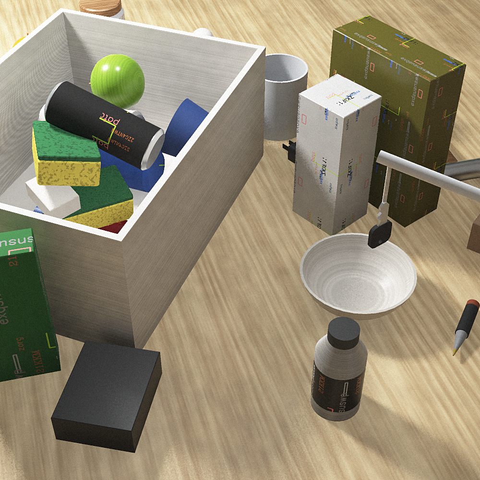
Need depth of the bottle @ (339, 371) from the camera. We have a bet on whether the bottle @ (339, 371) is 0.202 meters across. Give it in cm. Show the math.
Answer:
Actual span ~ 4.9 cm
Edge pixels: (313, 365), (365, 372)
Span in pixels = sqrt((365 - 313)**2 + (372 - 365)**2) = 52 px
Focal length ~ 820 px
Depth = focal length * actual span / span in pixels = 820 * 4.9 / 52 = 77.3 cm
